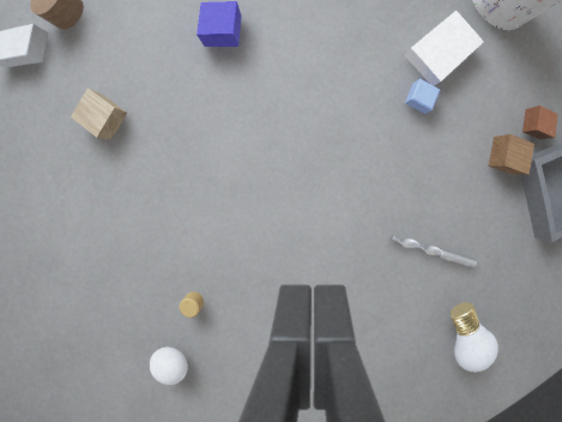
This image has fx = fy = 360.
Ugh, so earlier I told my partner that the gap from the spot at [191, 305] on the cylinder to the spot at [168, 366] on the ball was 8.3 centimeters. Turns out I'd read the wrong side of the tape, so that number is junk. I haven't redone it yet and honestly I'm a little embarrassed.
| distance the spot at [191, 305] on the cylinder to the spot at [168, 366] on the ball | 6.8 centimeters |
